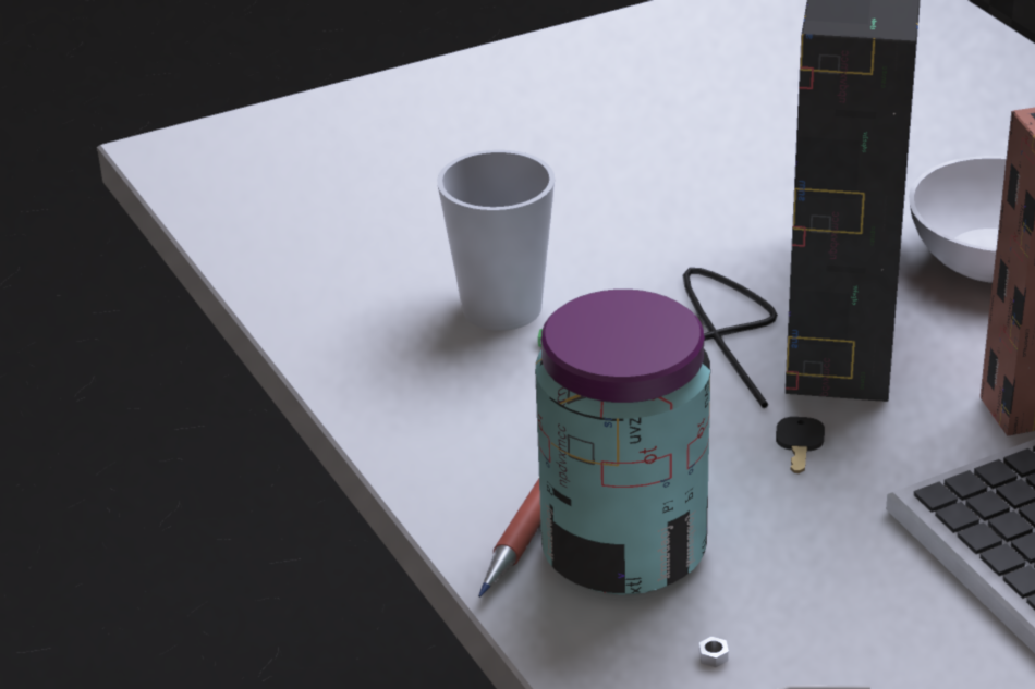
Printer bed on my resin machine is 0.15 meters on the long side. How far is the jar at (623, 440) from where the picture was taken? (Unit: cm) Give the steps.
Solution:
Real span ≈ 8.1 cm
Opposite edges: (538, 441), (708, 441)
Apparent span = 708 - 538 = 170 px
Focal length ≈ 2250 px
Distance from the camera = focal length · real span / apparent span = 2250 · 8.1 / 170 = 107.2 cm
